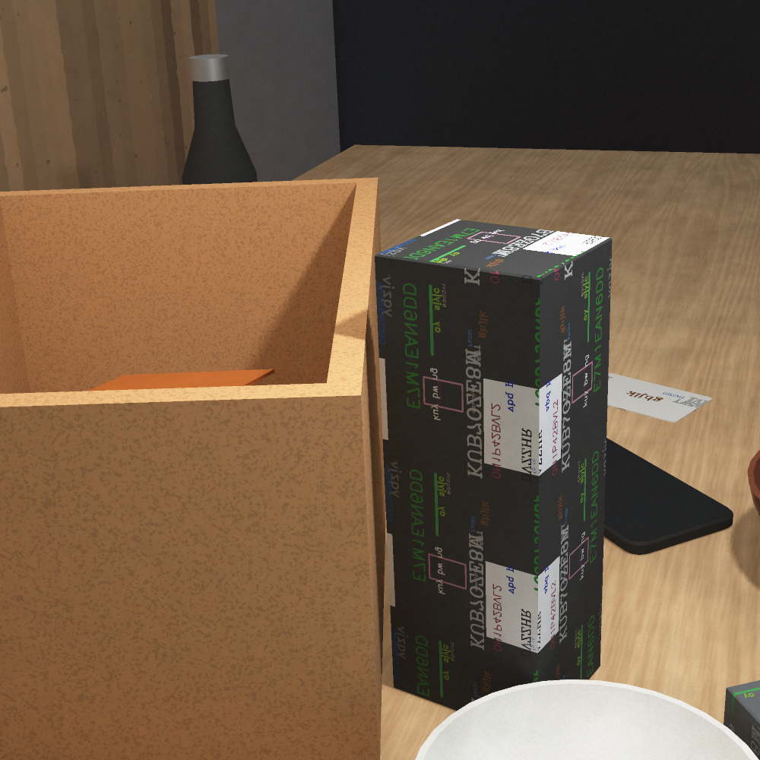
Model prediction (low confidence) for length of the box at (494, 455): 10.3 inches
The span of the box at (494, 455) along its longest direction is 8 inches.
